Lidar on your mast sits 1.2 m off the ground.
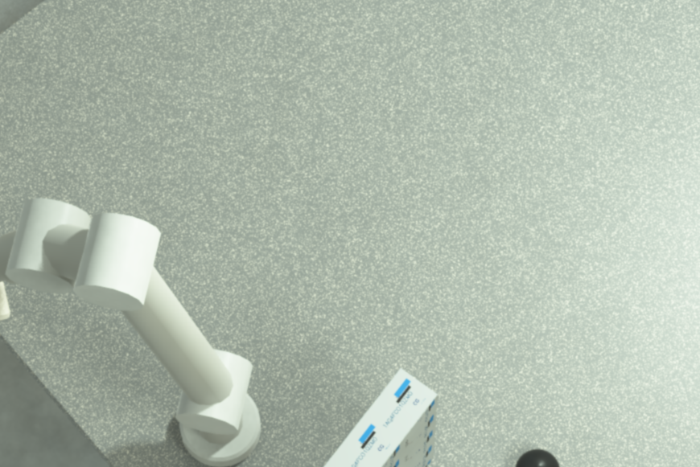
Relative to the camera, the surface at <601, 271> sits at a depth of 3.92 m.
